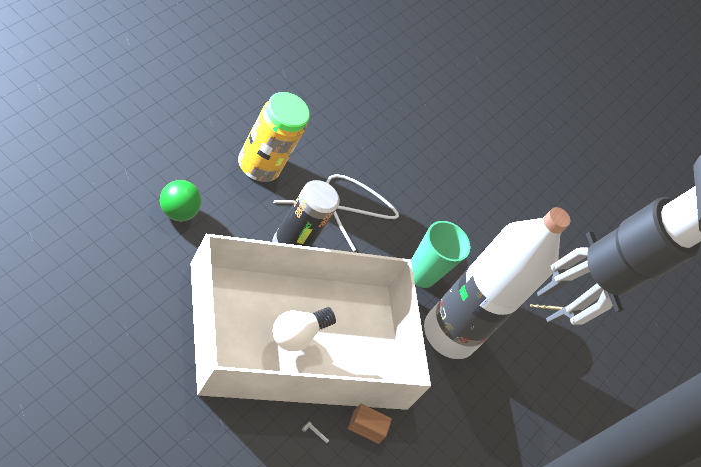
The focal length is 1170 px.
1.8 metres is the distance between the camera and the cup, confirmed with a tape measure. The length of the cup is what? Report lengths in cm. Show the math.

Depth ≈ 180.0 cm (given)
Edge pixels: (413, 270), (461, 230)
Span in the image = √((461 - 413)² + (270 - 230)²) = 62 px
Physical span = depth × span in the image / focal length = 180.0 × 62 / 1170 = 9.5 cm
